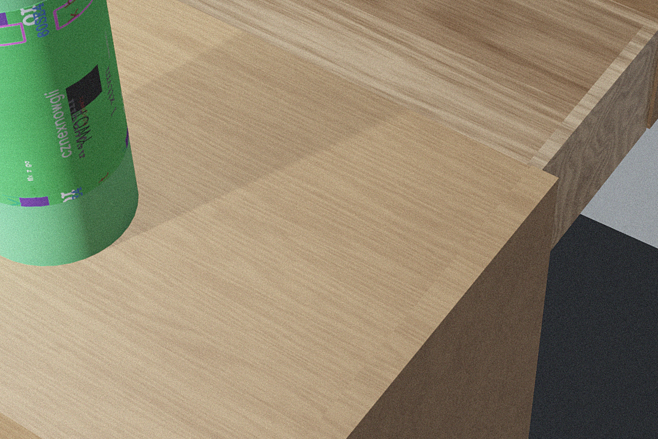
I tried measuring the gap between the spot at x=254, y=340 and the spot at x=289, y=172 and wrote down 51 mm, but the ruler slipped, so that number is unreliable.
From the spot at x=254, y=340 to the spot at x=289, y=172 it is 98 mm.
